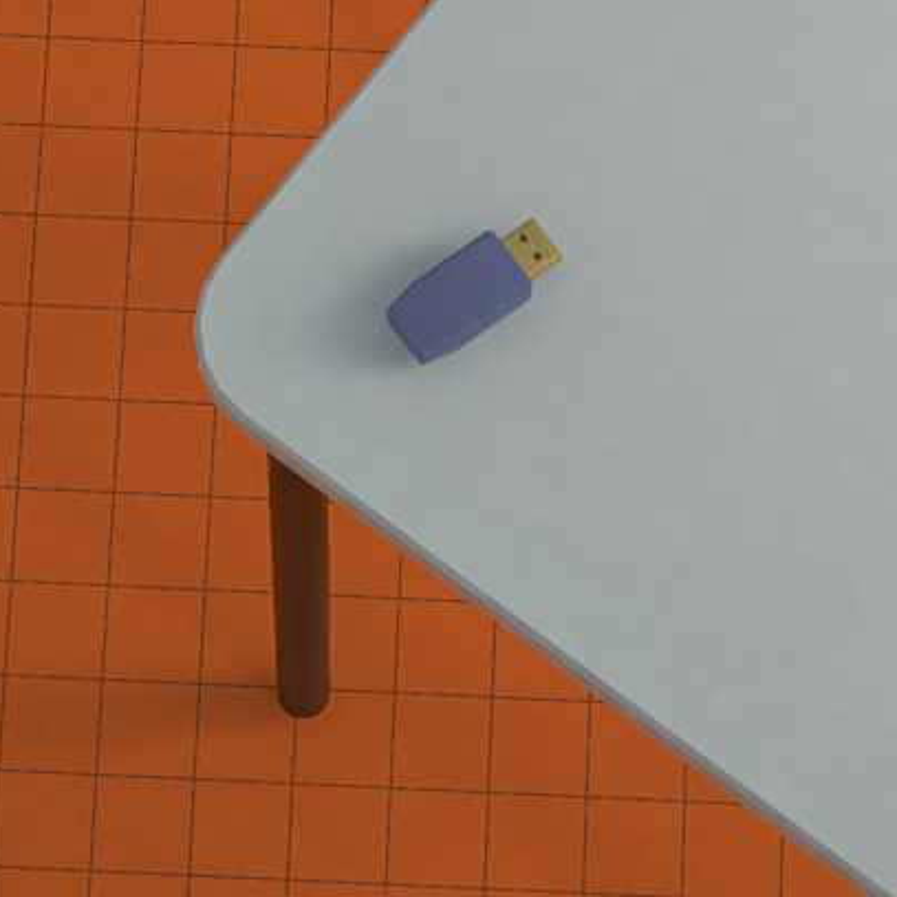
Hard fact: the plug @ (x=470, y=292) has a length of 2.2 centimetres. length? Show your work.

Real size ~ 2.2 cm (your figure)
So the length is 2.2 cm.
